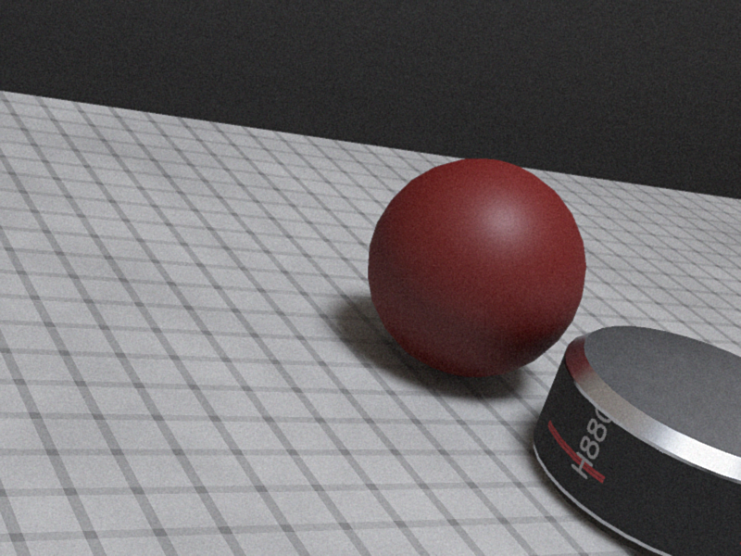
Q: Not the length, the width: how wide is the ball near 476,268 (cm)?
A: 6.5 cm
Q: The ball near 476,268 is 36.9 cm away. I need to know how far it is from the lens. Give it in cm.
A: 36.9 cm
